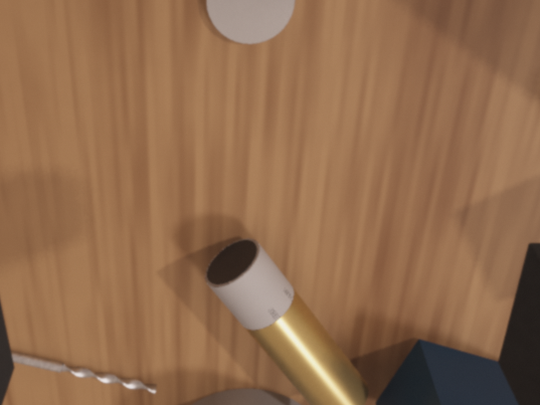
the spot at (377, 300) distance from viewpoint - 221 millimetres
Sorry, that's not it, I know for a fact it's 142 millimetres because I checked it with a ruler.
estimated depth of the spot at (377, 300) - 142 millimetres
